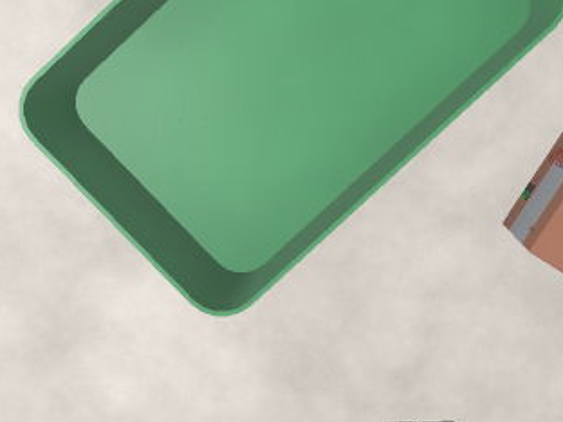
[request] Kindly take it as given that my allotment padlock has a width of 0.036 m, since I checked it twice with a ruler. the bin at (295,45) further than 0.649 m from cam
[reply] nope
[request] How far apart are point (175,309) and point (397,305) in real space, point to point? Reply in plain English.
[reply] It comes to 0.13 m.
